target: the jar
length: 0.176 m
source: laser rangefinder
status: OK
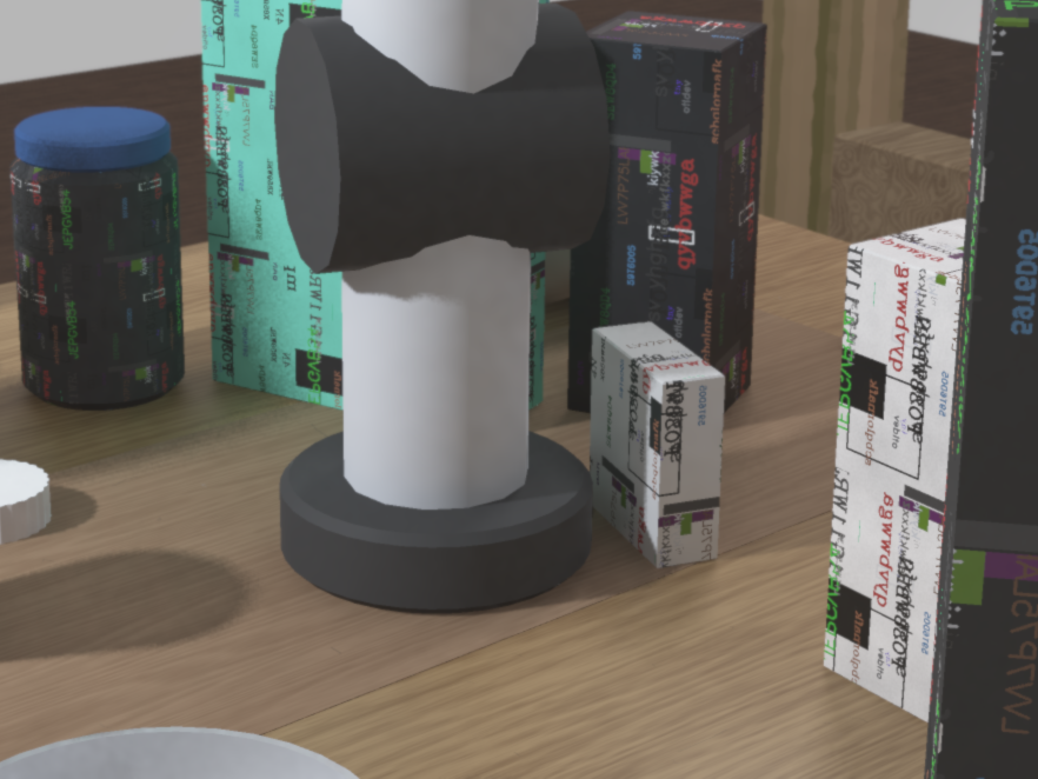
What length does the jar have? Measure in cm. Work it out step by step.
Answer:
Physical size = 17.6 cm (your figure)
Answer: 17.6 cm
